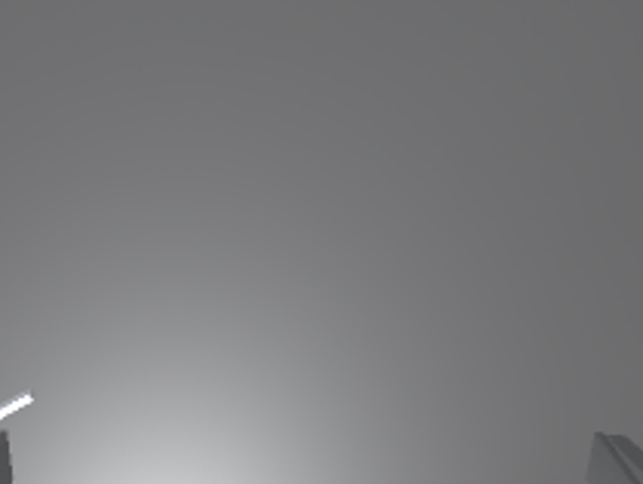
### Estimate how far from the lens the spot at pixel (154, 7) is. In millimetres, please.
Close to 147 millimeters.

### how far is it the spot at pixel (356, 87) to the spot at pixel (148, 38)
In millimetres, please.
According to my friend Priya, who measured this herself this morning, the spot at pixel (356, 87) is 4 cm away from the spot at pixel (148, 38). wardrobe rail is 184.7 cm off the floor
I get 40 millimeters.

